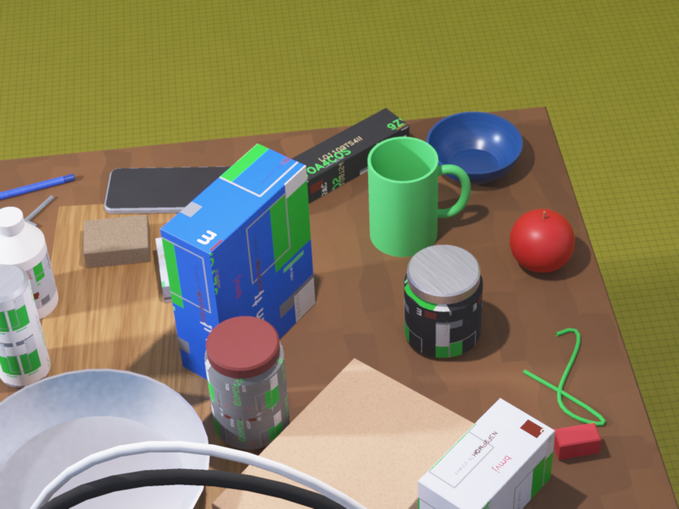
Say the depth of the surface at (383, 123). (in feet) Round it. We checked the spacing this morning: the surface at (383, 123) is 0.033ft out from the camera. It looks closer to 6ft, so I'd double-check that 0.033ft.
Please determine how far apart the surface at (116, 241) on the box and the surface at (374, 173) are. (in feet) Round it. 1ft
